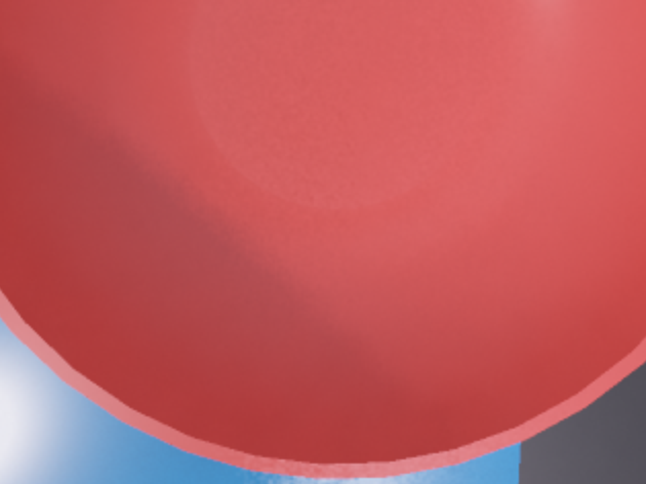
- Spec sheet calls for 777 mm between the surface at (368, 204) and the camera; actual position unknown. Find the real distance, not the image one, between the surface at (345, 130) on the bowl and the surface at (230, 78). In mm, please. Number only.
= 25
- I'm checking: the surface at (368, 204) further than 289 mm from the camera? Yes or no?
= no
